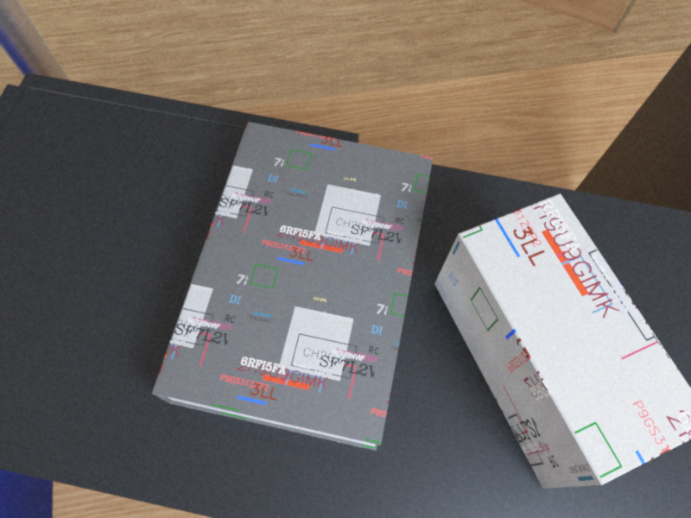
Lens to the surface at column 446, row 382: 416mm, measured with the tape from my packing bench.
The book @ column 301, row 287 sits 401mm from the camera.
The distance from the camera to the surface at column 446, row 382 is 416mm.
